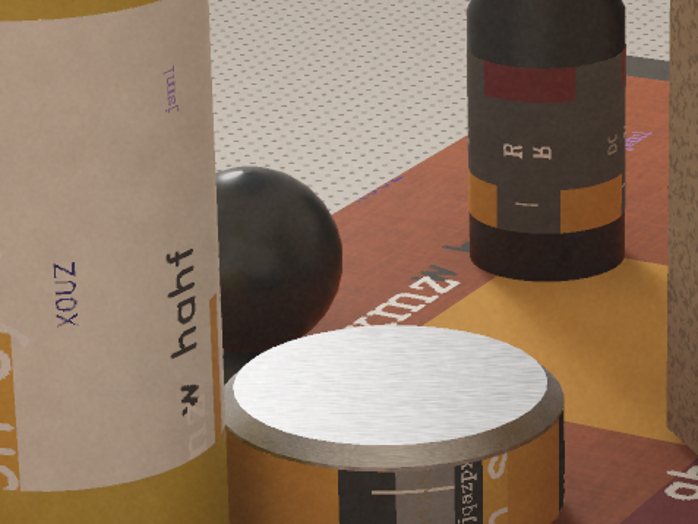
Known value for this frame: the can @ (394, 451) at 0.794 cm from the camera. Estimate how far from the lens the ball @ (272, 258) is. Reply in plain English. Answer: About 0.916 m.
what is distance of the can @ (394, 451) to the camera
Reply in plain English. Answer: I think there's been a mix-up: it looks like 0.794 m, not 0.794 cm.
